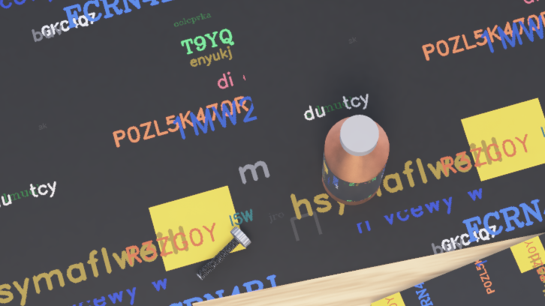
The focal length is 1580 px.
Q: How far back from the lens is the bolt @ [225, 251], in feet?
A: 4.4 feet.
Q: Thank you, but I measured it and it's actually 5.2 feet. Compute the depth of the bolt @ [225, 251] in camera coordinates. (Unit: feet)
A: 5.2 feet.
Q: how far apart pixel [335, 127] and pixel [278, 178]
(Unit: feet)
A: 0.5 feet.
